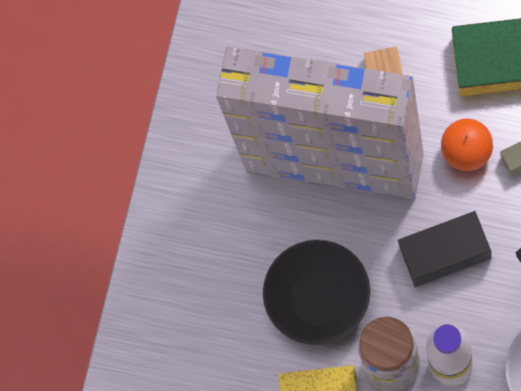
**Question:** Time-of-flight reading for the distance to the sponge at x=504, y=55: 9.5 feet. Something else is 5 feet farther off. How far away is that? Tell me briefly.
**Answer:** Going by the figure you gave, it's 14.5 feet.

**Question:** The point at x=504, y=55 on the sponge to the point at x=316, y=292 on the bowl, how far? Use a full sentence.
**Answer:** The 3D distance between the point at x=504, y=55 on the sponge and the point at x=316, y=292 on the bowl comes to 1.1 feet.

